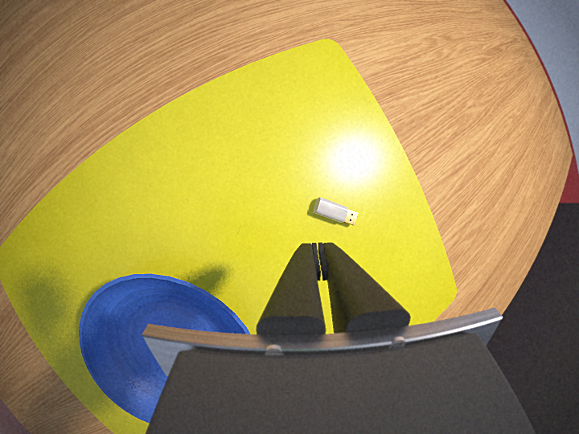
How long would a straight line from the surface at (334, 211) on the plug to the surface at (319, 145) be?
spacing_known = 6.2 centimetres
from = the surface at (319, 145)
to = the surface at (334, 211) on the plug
6.2 centimetres
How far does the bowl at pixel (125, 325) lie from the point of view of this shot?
17.5 centimetres
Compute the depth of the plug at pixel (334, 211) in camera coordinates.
21.3 centimetres
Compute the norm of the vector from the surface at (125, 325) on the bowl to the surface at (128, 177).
13 centimetres
